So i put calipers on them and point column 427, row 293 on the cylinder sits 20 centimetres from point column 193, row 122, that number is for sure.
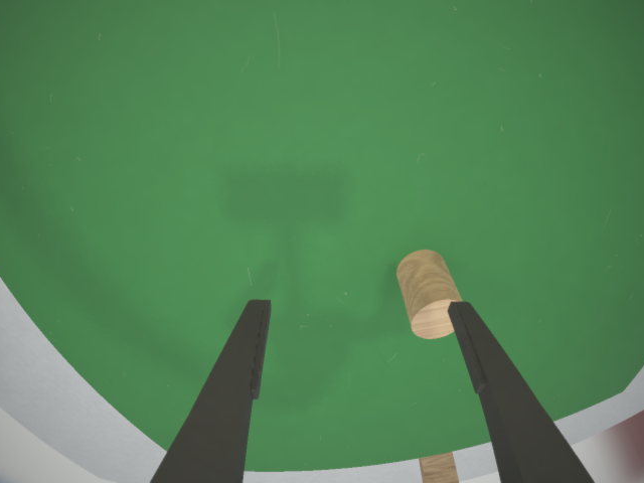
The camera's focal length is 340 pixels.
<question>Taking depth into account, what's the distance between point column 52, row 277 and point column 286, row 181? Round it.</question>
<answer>approx. 28 centimetres</answer>
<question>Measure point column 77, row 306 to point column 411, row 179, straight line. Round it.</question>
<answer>approx. 36 centimetres</answer>
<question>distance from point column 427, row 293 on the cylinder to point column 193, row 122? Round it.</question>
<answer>20 centimetres</answer>
